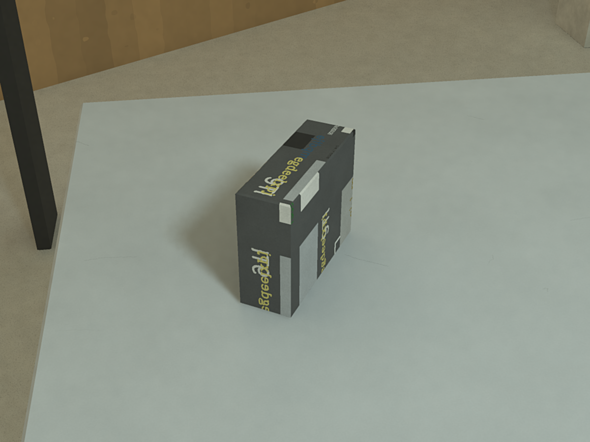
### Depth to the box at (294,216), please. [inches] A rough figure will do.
Around 15 inches.

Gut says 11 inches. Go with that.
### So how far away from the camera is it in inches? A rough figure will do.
Around 15 inches.

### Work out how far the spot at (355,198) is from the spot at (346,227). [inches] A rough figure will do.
Around 2 inches.

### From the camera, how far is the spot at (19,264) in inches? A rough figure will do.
Around 68 inches.

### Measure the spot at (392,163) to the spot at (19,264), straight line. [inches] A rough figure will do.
Around 54 inches.

